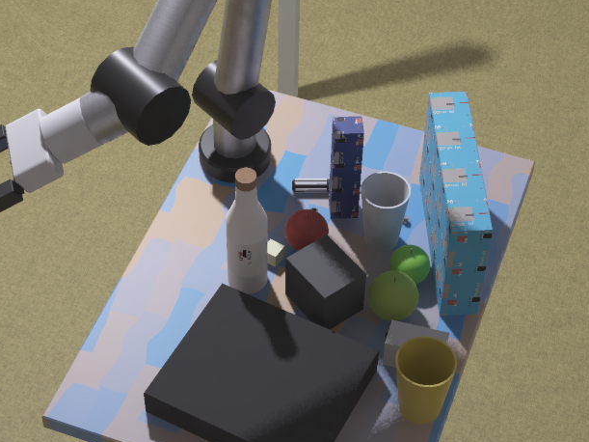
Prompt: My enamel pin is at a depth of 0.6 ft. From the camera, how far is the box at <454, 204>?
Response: 7 ft

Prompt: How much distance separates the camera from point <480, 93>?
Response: 12 ft

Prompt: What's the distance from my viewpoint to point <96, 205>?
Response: 11 ft

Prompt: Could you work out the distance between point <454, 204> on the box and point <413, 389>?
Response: 1 ft

